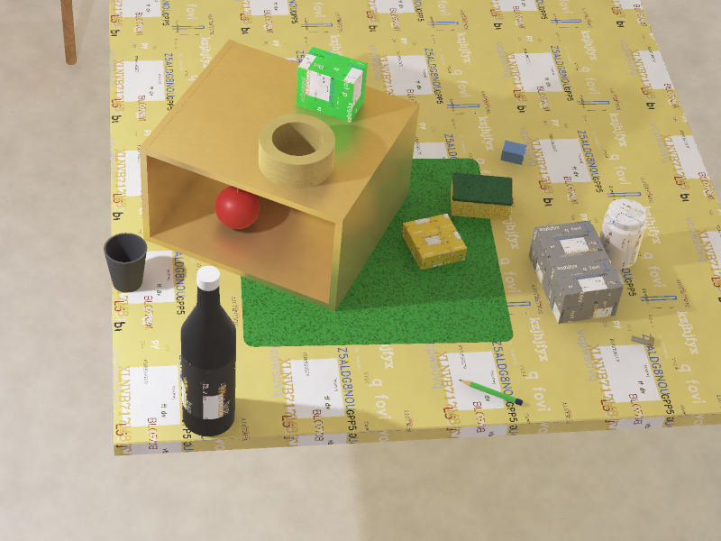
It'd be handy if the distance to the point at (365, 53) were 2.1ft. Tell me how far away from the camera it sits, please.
9.4ft.
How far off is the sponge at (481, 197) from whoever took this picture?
8.4ft.
